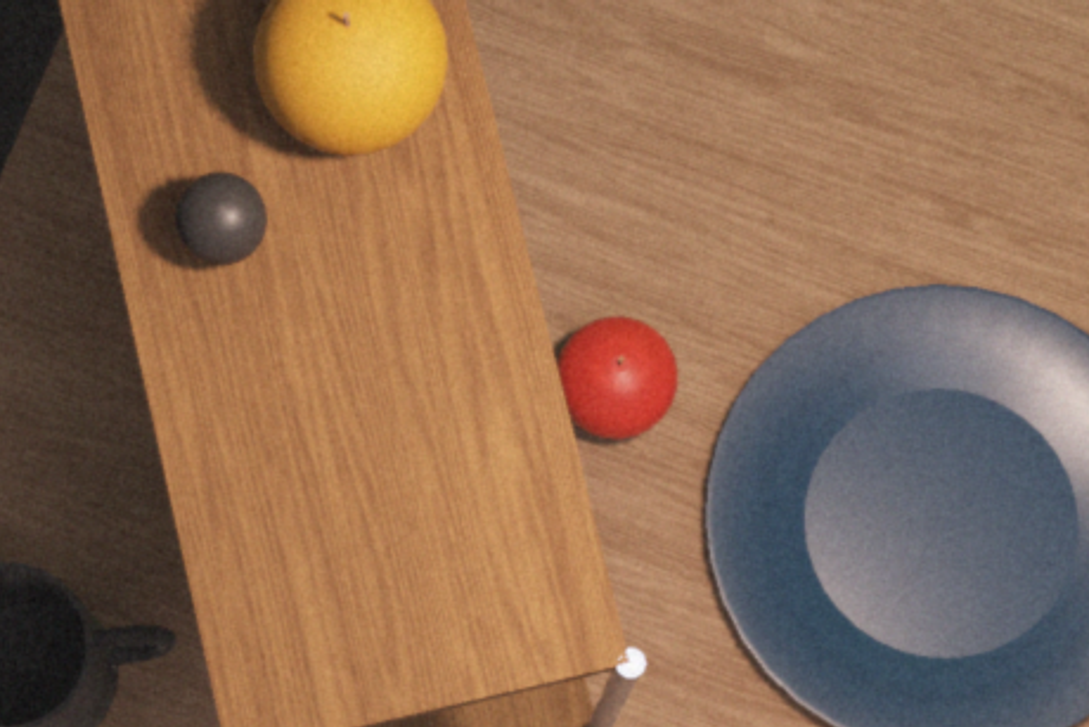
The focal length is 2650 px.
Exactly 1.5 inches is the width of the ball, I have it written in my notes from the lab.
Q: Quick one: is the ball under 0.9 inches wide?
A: No
